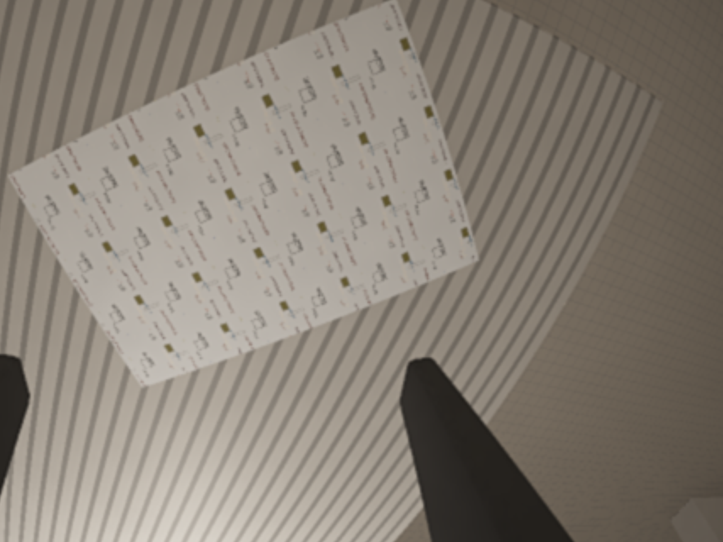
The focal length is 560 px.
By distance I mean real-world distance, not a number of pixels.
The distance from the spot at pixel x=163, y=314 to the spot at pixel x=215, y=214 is 94 mm.
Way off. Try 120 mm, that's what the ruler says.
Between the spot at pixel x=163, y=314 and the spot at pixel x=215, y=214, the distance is 120 mm.
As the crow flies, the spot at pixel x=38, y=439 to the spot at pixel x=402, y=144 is 535 mm.
